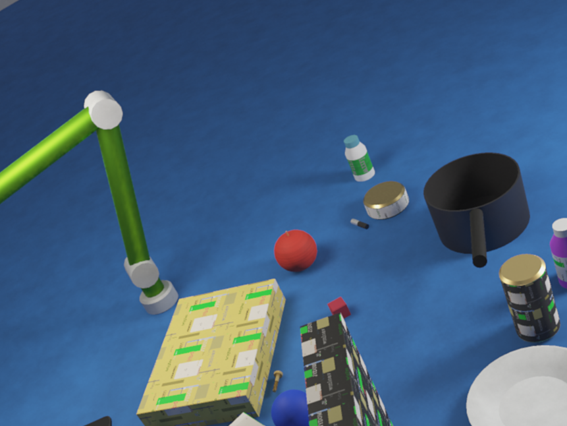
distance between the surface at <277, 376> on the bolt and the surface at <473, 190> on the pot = 1.7 ft
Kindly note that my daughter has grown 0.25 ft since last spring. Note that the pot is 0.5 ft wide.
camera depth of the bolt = 4.3 ft
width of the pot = 0.5 ft
